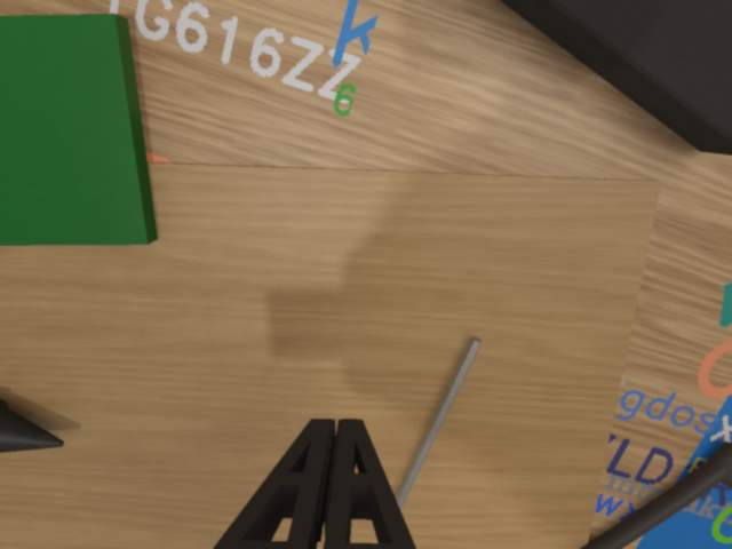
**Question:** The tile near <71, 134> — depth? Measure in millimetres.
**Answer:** 133mm

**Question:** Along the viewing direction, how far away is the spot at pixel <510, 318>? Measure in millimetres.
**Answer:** 152mm

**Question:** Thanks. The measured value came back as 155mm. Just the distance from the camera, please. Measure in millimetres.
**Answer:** 155mm

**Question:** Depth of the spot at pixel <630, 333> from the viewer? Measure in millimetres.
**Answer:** 157mm

